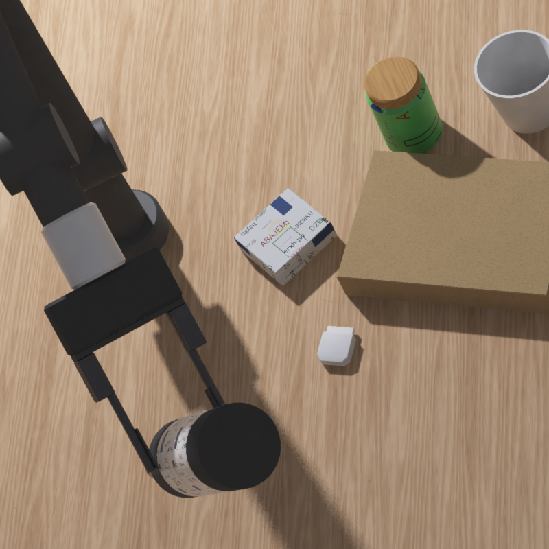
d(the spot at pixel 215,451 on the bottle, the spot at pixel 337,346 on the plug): 0.4 m
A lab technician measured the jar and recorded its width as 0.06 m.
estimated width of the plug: 0.03 m
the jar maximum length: 0.11 m
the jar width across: 0.06 m
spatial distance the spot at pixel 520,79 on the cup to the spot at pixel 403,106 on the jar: 0.14 m
